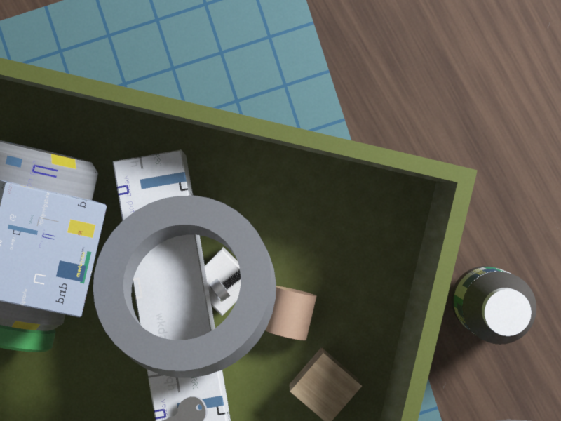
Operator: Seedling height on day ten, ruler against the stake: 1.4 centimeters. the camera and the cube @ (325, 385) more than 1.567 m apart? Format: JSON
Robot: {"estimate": false}
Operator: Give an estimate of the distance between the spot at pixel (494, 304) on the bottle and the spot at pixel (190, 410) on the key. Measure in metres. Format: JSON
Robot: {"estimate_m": 0.209}
